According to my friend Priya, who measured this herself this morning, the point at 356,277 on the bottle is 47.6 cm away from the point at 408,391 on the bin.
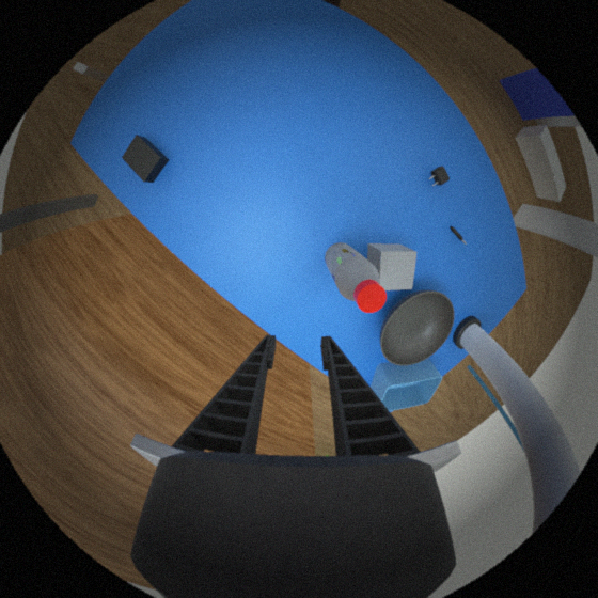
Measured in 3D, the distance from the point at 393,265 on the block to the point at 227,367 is 66.7 cm.
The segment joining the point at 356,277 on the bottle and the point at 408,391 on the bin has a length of 47.6 cm.
